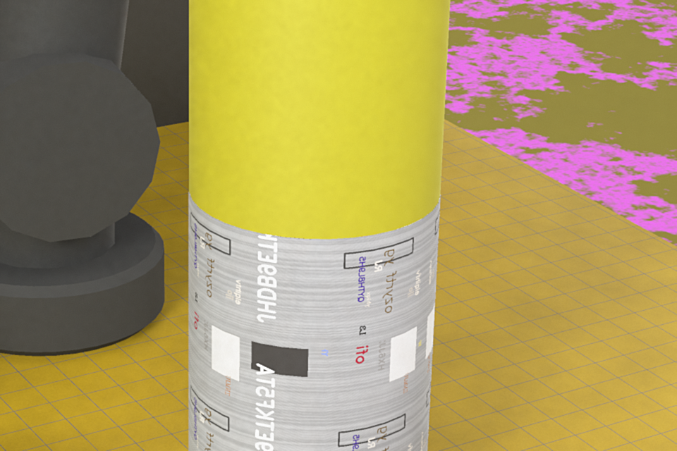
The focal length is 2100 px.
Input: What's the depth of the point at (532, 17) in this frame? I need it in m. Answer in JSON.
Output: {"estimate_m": 3.857}
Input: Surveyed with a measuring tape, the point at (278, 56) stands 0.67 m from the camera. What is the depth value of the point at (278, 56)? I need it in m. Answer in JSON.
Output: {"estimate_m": 0.67}
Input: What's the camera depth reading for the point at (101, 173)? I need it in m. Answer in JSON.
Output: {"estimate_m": 0.93}
